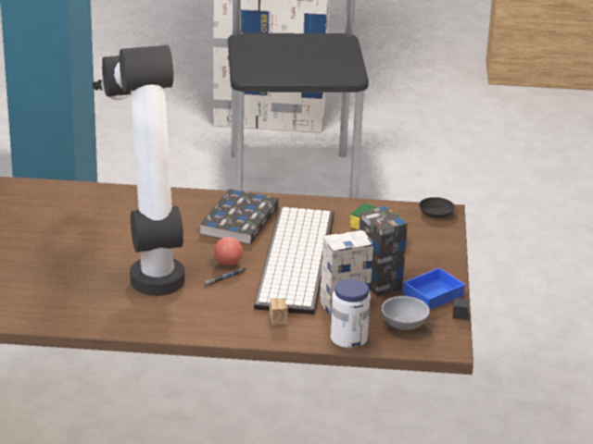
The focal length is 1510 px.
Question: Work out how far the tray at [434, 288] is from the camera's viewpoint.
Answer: About 3.33 metres

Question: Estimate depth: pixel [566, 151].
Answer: About 5.43 metres

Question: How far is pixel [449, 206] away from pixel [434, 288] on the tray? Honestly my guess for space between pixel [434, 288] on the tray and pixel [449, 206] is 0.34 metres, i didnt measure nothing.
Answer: About 0.36 metres

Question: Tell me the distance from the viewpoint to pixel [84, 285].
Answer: About 3.3 metres

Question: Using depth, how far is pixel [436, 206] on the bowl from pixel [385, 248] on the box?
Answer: About 0.44 metres

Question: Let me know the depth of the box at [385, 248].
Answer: About 3.24 metres

